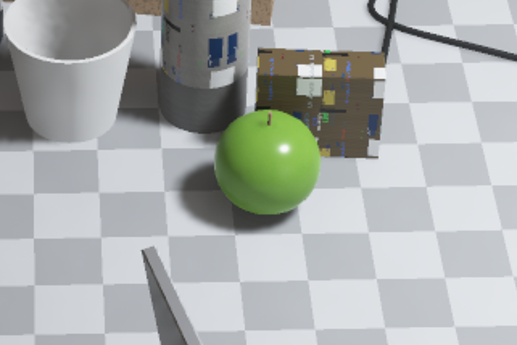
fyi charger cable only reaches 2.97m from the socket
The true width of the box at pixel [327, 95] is 0.08m.
